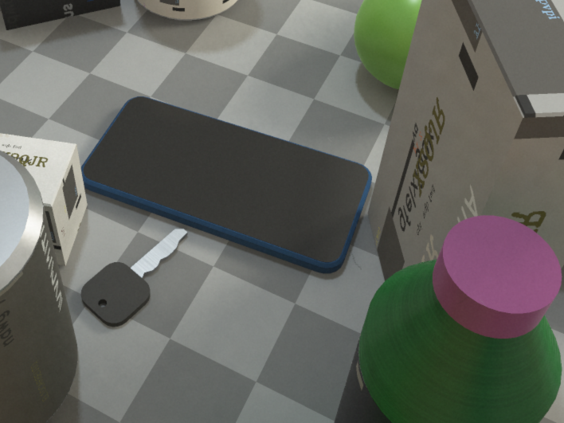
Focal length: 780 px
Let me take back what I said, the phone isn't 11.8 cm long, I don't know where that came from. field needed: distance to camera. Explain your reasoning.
Real size ≈ 14.0 cm
Opposite edges: (103, 134), (356, 224)
Size in the image = √((356 − 103)² + (224 − 134)²) = 269 px
Distance from the camera = focal length × real size ÷ size in the image = 780 × 14.0 ÷ 269 = 40.6 cm
